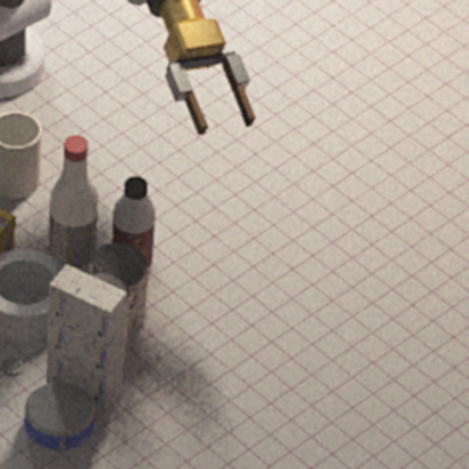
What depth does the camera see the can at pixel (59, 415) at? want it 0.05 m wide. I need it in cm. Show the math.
Physical size ≈ 8.4 cm
Endpoints: (24, 416), (94, 416)
Size in the image = 94 - 24 = 70 px
Focal length ≈ 3620 px
Distance = focal length * physical size / size in the image = 3620 * 8.4 / 70 = 434.4 cm
